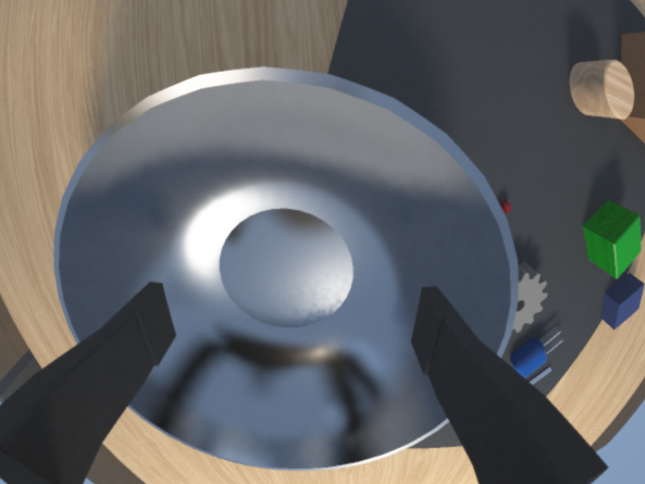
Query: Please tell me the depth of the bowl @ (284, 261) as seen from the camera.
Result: 0.141 m.
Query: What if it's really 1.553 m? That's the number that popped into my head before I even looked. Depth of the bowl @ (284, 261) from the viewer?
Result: 0.141 m.
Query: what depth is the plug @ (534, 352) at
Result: 0.158 m.
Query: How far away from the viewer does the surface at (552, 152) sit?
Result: 0.122 m.
